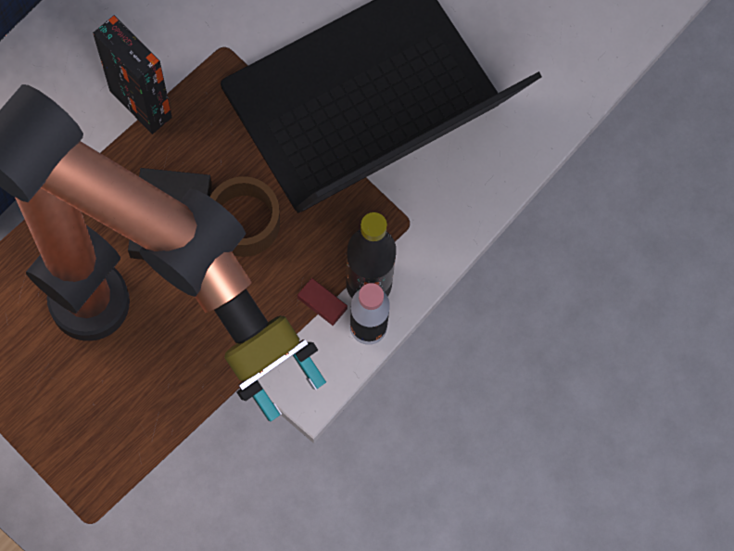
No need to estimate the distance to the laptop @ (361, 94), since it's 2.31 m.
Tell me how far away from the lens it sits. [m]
Based on your figure, 2.31 m.
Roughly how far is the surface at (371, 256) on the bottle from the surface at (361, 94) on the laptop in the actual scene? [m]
0.32 m
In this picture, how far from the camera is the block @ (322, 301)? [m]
2.21 m.
